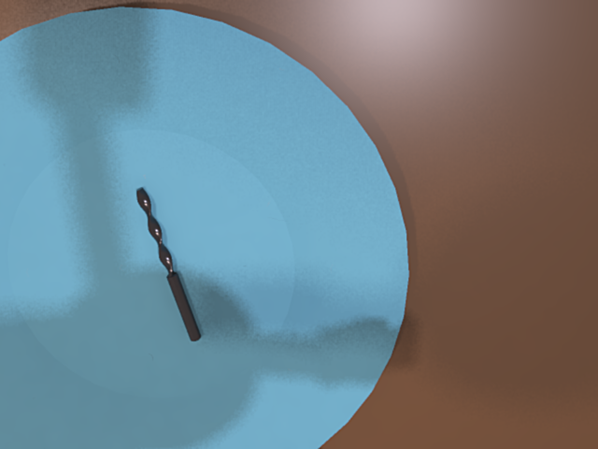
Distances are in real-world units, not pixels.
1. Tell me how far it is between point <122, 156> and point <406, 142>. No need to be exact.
4in
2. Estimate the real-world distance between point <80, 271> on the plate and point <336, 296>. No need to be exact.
4in
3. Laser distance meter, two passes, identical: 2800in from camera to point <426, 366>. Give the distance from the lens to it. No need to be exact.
It looks closer to 11in, so I'd double-check that 2800in.
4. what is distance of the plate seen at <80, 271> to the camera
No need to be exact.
10in
